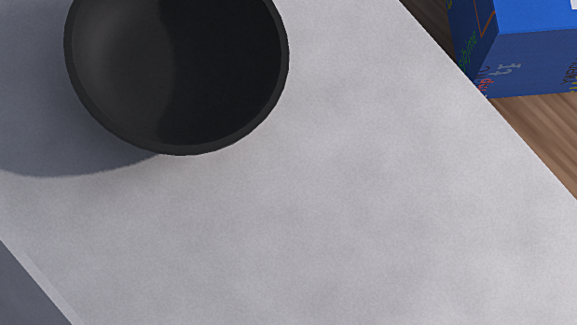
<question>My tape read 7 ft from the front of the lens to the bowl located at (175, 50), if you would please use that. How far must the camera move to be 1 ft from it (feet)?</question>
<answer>6 ft.</answer>
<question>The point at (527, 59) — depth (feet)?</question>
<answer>8 ft.</answer>
